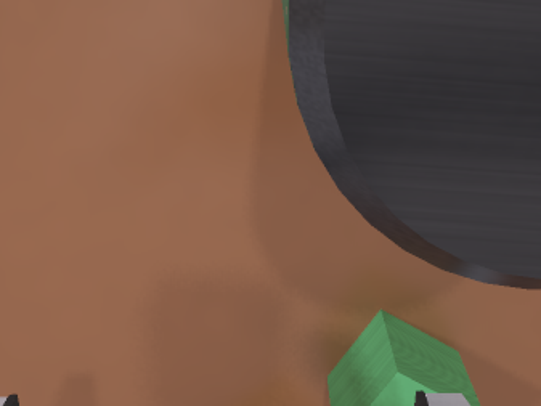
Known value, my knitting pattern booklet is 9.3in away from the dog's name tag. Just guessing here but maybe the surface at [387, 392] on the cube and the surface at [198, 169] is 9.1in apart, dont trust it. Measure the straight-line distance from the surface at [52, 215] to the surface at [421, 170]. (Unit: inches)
~6in
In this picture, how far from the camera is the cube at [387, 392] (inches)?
~7.8in
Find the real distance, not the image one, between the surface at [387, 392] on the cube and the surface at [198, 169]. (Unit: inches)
~3.3in
